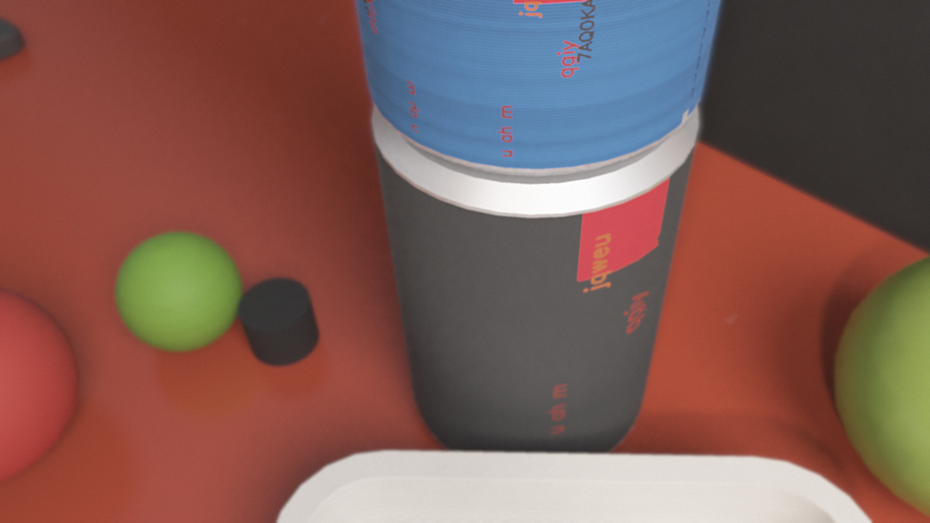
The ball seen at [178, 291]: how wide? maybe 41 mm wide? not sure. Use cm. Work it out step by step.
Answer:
Distance ≈ 25.5 cm
Opposite edges: (118, 276), (237, 306)
Apparent span = sqrt((237 - 118)^2 + (306 - 276)^2) = 123 px
Focal length ≈ 790 px
Real span = distance * apparent span / focal length = 25.5 * 123 / 790 = 4.0 cm
